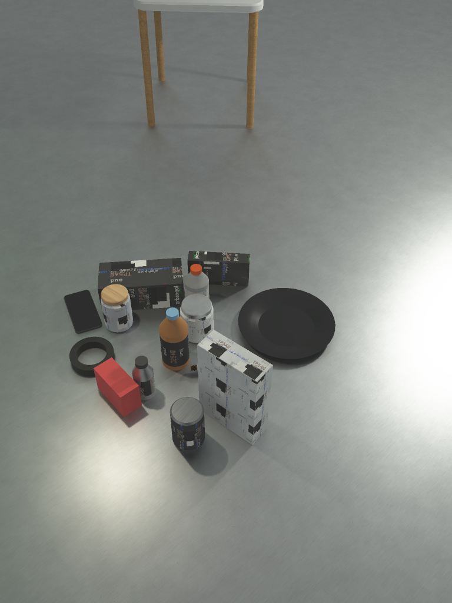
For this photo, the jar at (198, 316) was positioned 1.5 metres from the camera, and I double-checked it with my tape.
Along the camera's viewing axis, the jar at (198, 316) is 1.5 metres out.
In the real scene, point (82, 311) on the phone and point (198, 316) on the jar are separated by 0.3 metres, point to point.
